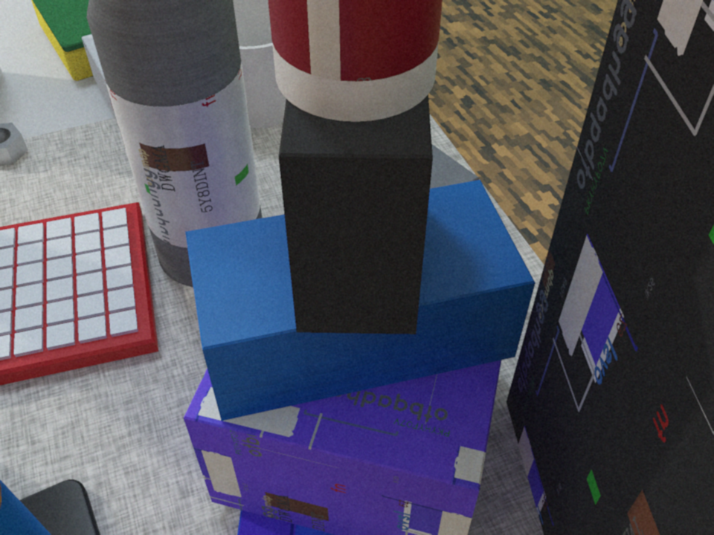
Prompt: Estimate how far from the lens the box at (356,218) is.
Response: 0.25 metres

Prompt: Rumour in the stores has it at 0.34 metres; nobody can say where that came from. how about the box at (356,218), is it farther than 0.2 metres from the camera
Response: yes

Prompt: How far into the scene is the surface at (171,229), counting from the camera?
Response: 0.47 metres

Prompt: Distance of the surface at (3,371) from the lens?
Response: 0.45 metres

